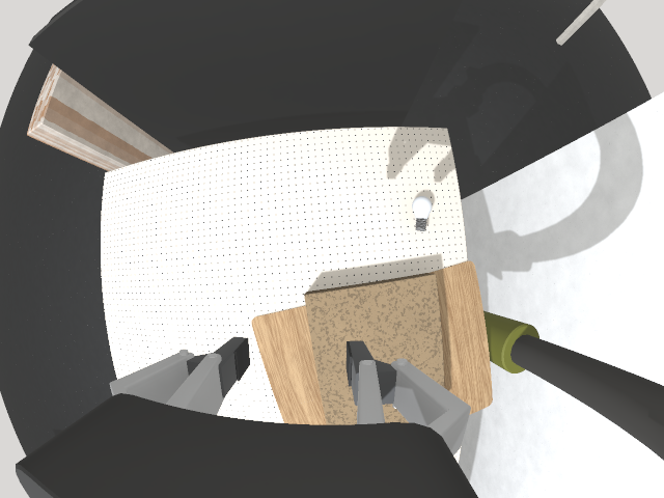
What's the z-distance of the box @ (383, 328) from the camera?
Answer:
34.6 cm.
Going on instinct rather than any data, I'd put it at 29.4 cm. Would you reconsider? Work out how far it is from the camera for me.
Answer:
34.6 cm.
